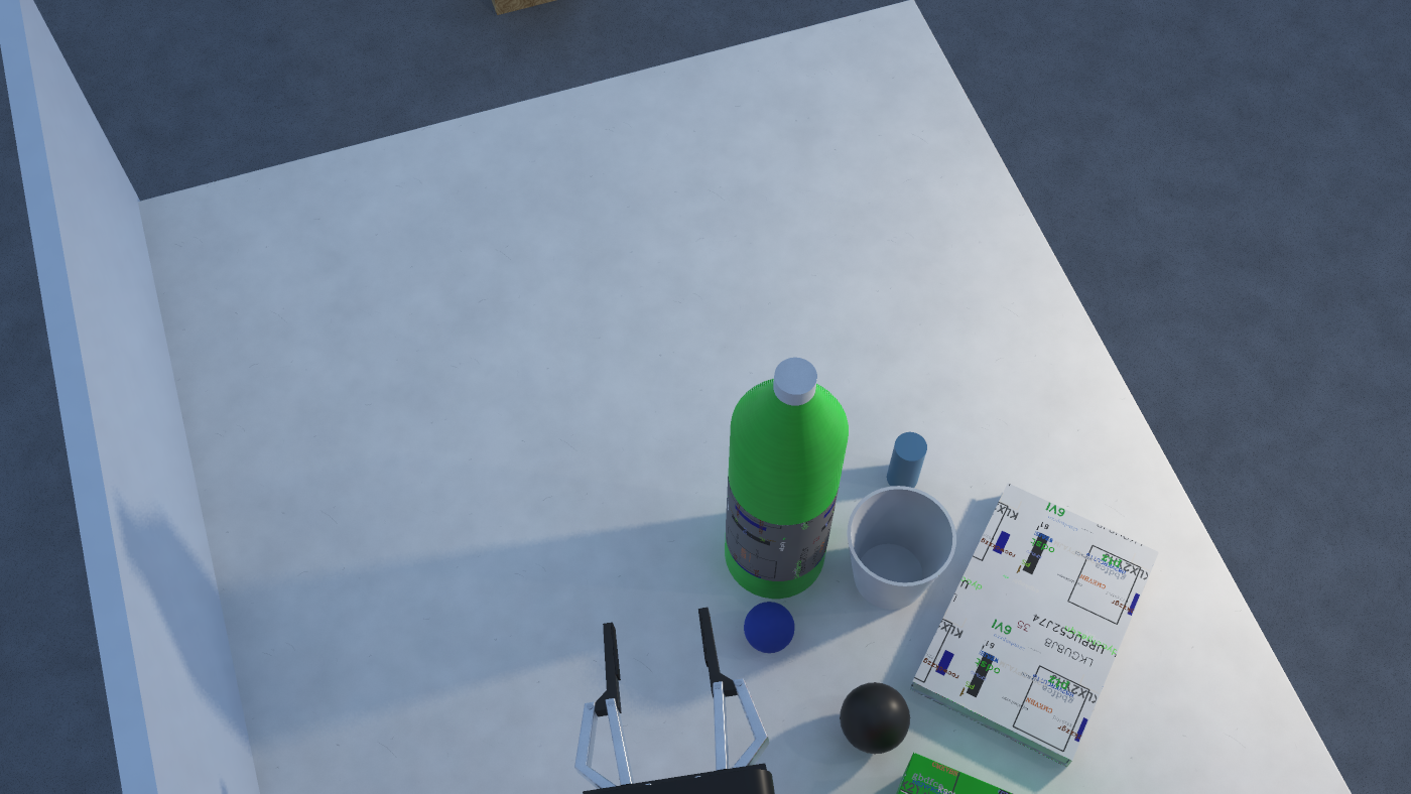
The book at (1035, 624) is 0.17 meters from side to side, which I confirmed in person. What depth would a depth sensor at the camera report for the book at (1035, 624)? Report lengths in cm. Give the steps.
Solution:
Real span = 17.0 cm (from the question)
Endpoints: (958, 587), (1113, 659)
Span in pixels = √((1113 − 958)² + (659 − 587)²) = 171 px
Focal length ≈ 1520 px
Depth = focal length × real span / span in pixels = 1520 × 17.0 / 171 = 151.1 cm
